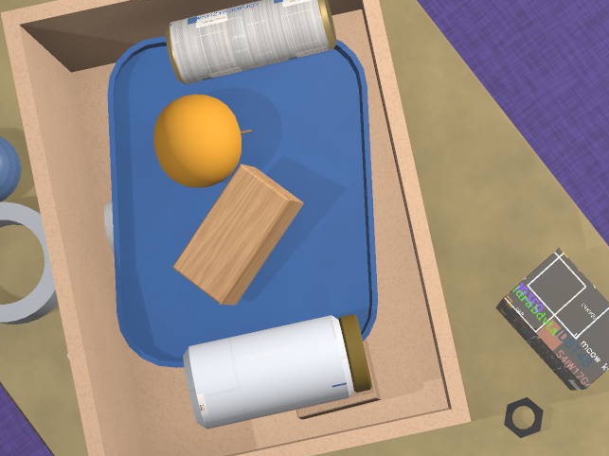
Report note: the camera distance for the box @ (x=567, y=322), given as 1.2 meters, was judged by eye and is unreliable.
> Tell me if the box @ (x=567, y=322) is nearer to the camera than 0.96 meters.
no
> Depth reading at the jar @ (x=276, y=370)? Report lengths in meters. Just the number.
1.46
